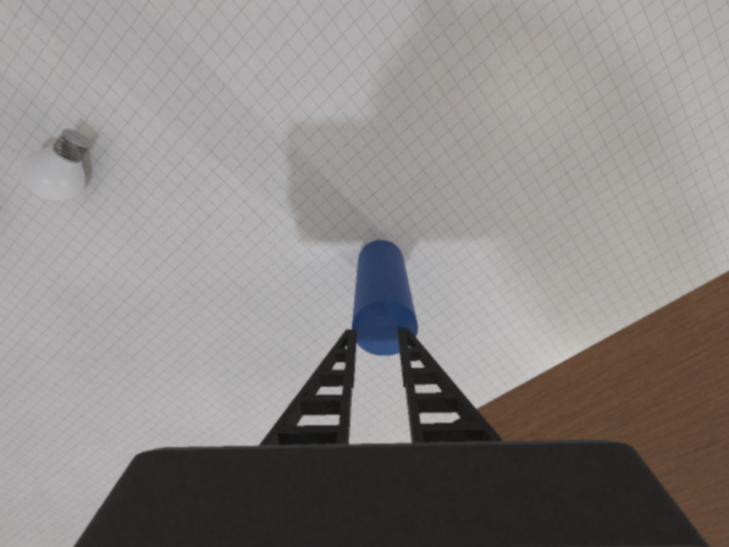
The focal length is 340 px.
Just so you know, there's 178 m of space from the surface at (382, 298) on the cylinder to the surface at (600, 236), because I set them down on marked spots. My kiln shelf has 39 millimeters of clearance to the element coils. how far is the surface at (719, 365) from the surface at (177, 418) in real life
About 2071 millimeters, straight-line.

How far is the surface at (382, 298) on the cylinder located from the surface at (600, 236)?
It looks closer to 178 millimeters, so I'd double-check that 178 m.

